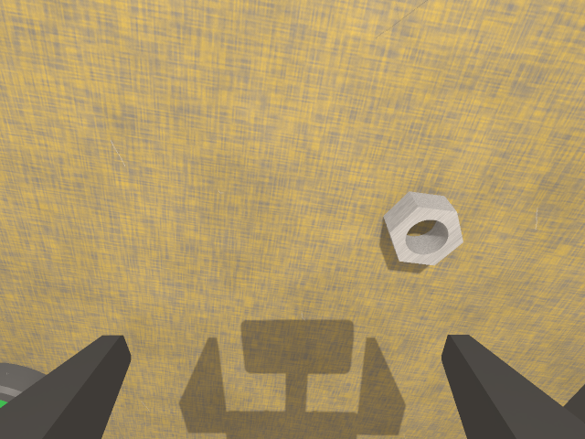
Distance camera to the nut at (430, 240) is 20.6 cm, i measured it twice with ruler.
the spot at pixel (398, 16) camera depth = 15.6 cm.
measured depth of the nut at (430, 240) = 20.6 cm.
